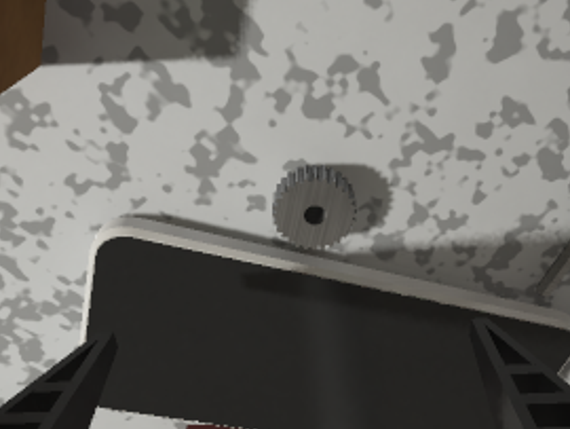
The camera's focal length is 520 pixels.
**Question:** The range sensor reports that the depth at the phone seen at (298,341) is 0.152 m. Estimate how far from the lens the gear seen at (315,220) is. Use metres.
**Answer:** 0.132 m

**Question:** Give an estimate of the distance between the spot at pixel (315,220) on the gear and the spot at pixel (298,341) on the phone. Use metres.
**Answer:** 0.04 m

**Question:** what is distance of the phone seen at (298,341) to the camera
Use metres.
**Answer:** 0.152 m

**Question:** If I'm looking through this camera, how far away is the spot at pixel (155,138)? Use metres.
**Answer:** 0.127 m

